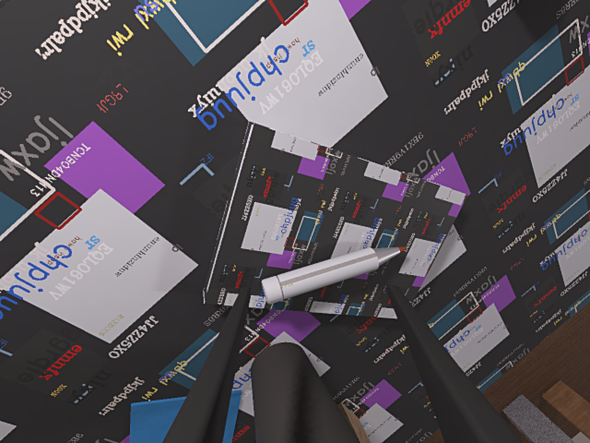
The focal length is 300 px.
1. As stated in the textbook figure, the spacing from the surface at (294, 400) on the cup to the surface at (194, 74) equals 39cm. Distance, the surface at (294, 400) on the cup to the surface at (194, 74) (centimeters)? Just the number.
39
